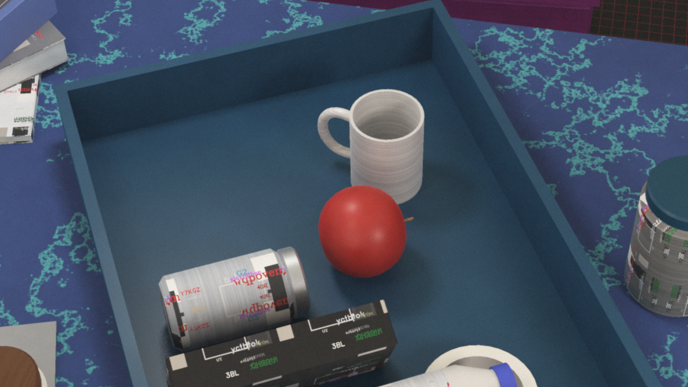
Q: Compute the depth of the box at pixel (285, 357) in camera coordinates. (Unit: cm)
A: 112.7
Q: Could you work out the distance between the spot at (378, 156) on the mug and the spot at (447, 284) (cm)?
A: 13.4
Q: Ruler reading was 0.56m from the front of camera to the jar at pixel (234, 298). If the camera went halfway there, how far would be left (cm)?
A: 28
